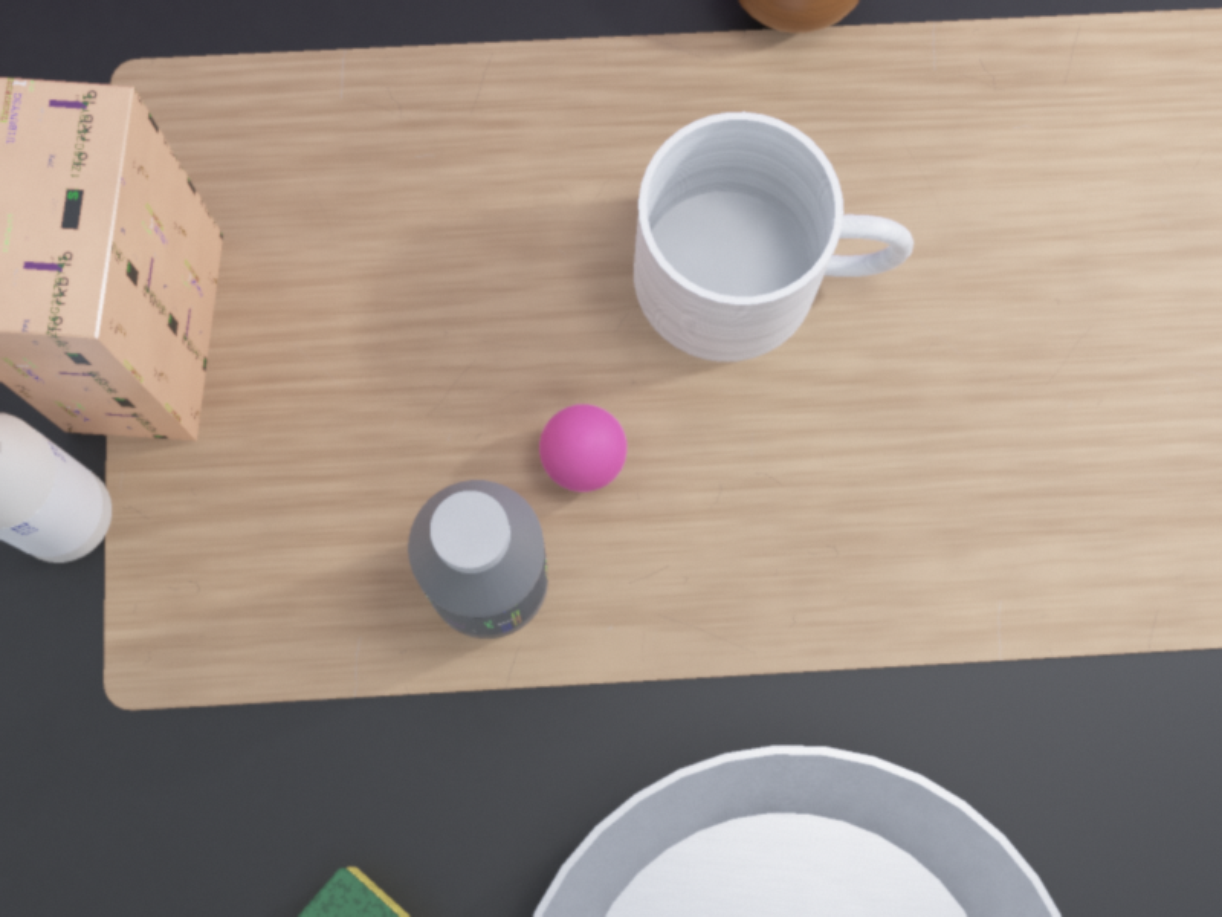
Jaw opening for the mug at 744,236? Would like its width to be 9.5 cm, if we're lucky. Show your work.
Distance ≈ 73.3 cm
Endpoints: (639, 298), (832, 169)
Span in the image = √((832 − 639)² + (298 − 169)²) = 232 px
Focal length ≈ 1650 px
Actual span = distance × span in the image / focal length = 73.3 × 232 / 1650 = 10.3 cm
